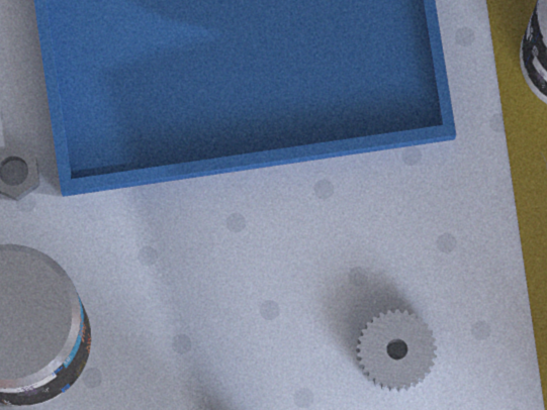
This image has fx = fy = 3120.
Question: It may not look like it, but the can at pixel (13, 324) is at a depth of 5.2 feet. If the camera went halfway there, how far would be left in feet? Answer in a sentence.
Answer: It works out to 2.6 feet.

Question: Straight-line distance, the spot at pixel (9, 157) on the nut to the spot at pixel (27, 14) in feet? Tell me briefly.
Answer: 0.3 feet

